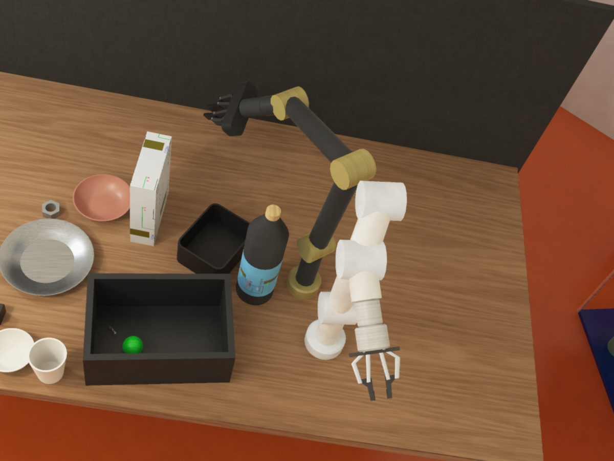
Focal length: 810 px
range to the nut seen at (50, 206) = 191 centimeters
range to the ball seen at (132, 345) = 171 centimeters
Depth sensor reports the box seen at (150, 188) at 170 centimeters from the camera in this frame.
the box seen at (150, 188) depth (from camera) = 170 centimeters
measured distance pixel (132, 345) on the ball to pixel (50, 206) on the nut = 42 centimeters
